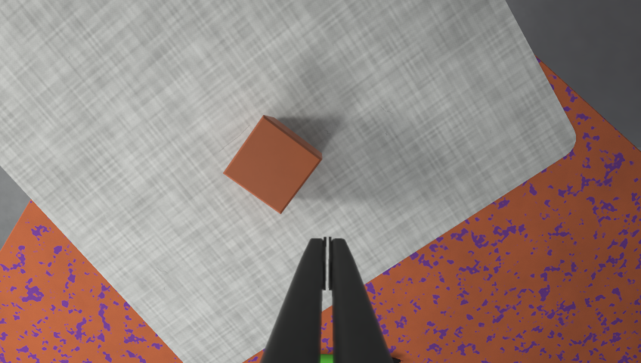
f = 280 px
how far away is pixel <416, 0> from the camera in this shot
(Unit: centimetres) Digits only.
21.5

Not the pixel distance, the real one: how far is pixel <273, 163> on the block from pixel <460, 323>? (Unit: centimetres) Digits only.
23.3

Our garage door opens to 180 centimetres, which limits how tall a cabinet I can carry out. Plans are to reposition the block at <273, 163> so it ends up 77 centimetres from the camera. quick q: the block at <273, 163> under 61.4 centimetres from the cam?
yes

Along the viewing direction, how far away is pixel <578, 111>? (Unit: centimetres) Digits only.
23.1

